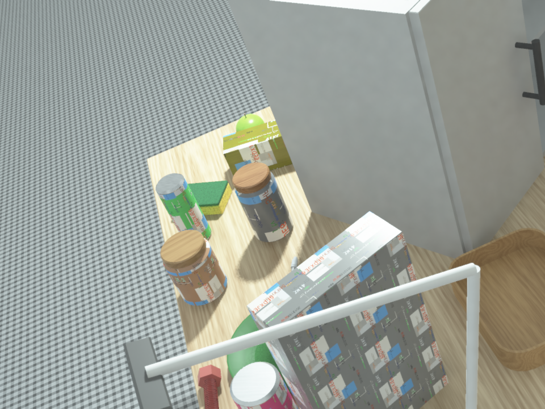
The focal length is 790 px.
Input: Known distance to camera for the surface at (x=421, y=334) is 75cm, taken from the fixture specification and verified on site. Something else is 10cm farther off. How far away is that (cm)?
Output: 85cm
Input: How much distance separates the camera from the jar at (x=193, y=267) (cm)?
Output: approximately 96.9cm
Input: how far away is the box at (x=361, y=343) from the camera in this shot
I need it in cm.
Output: approximately 70.5cm
